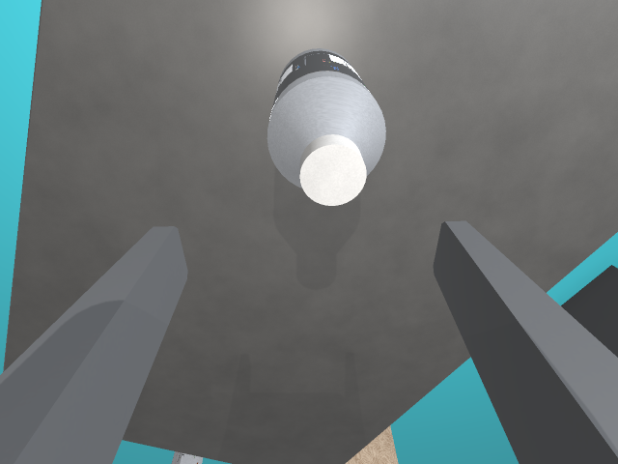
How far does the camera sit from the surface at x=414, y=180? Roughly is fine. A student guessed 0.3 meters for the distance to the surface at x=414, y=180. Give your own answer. 0.34 meters
